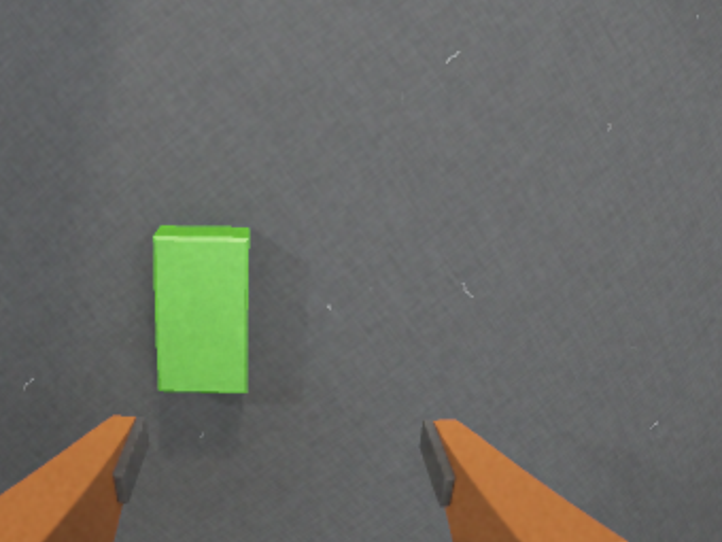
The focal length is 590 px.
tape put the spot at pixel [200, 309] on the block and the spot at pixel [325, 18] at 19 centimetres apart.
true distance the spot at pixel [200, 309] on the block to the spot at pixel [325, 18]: 19 centimetres
